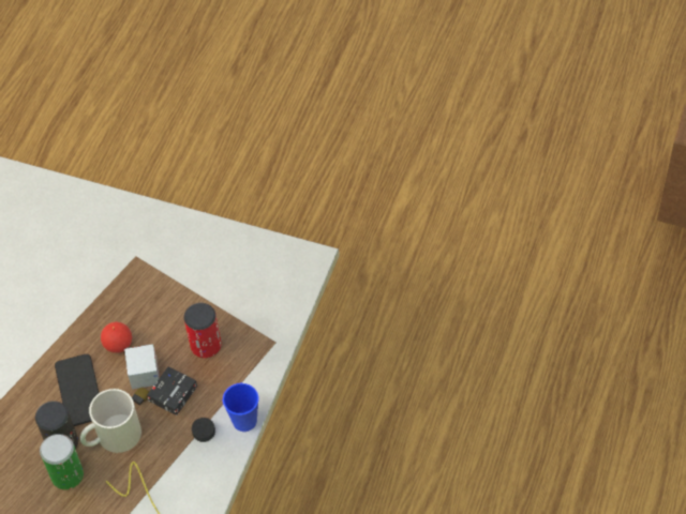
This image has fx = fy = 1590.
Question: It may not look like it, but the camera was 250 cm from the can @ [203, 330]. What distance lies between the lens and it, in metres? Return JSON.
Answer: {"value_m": 2.5}

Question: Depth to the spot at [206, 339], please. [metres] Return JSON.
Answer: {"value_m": 2.53}

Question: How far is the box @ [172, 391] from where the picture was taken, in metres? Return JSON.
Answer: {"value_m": 2.52}

